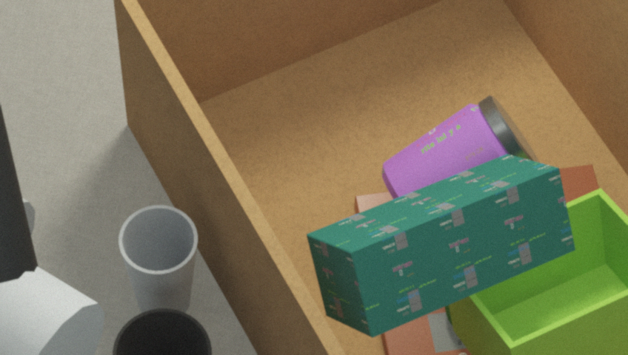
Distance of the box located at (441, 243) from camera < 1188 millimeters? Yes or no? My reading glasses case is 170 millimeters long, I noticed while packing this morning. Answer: No
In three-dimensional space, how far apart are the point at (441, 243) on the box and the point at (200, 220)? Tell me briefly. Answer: ~278 millimeters
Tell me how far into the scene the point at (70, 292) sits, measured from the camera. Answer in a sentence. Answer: Its depth is about 1158 millimeters.
